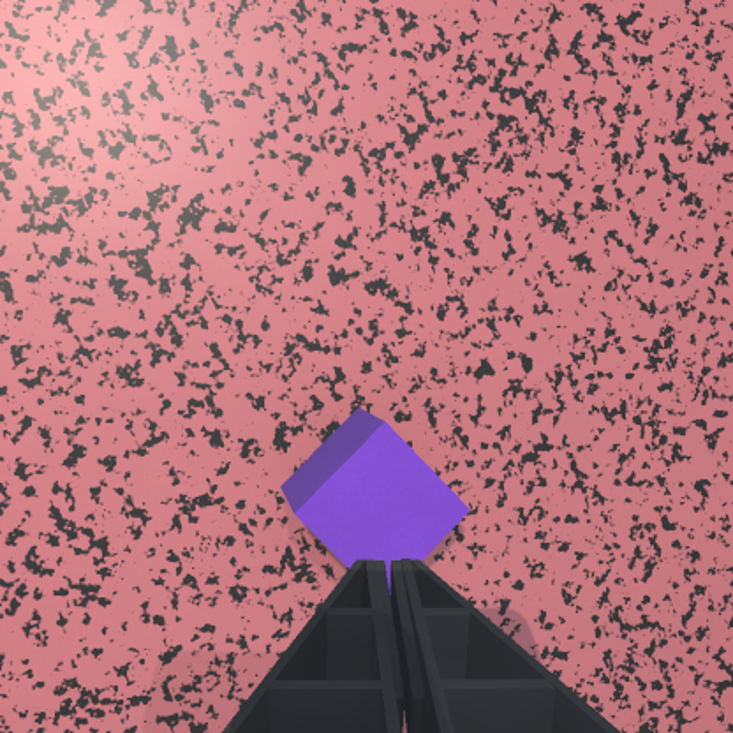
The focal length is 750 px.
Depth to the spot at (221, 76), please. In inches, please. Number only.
7.7

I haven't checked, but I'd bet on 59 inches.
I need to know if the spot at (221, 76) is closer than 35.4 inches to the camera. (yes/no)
yes

